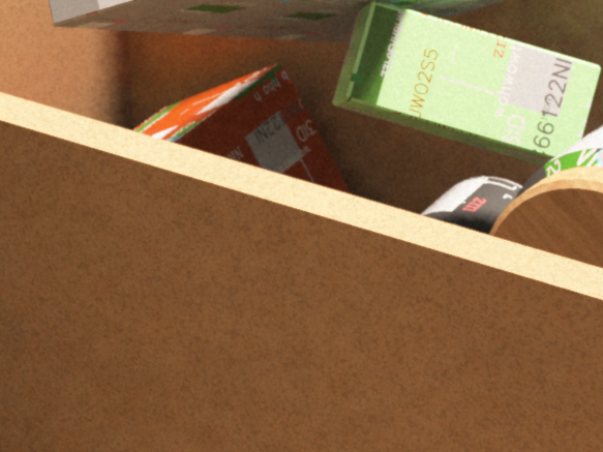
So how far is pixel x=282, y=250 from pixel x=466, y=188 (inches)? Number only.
8.6
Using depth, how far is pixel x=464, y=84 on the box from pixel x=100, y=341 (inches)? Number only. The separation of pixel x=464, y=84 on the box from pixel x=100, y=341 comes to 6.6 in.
6.6
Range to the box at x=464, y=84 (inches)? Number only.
35.2
